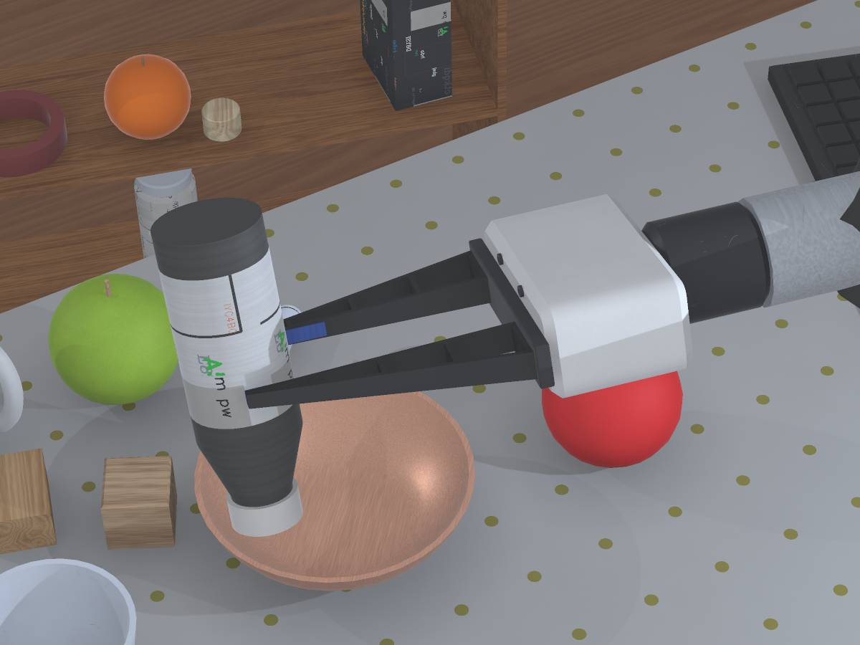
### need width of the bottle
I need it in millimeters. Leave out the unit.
43

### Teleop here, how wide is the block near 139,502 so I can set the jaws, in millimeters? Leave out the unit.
39

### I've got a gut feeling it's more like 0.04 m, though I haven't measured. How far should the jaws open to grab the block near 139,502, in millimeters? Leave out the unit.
39

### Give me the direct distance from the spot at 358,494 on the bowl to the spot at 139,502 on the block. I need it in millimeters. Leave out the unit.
116

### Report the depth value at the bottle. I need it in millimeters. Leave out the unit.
951

